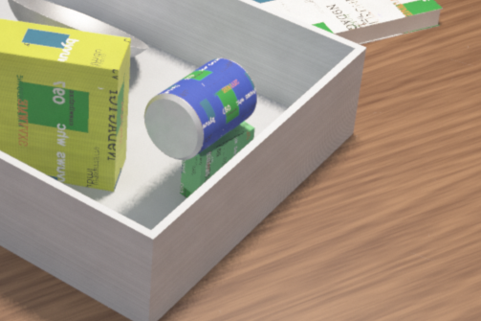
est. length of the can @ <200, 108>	12 cm
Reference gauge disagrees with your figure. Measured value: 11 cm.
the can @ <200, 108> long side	11 cm
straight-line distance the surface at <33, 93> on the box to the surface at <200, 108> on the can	16 cm
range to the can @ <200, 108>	135 cm
